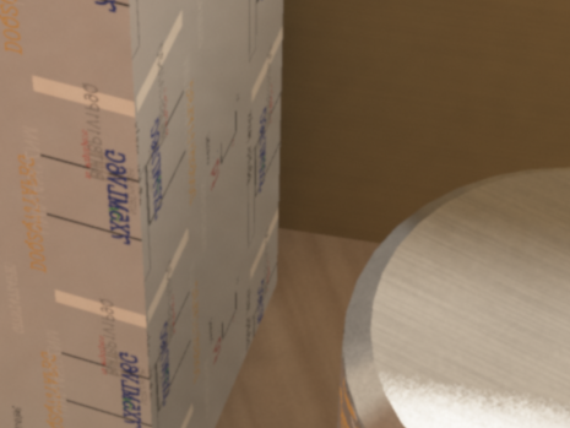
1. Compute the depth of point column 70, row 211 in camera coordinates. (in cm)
35.4 cm.
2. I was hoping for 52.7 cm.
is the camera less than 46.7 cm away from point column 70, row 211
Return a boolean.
True
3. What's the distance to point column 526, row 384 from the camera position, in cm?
32.7 cm.
